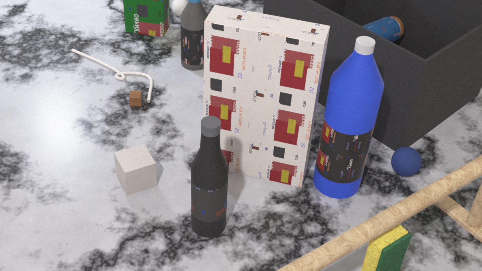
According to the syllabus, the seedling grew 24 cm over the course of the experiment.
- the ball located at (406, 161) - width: 5.5 cm
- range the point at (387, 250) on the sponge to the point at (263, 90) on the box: 33.9 cm
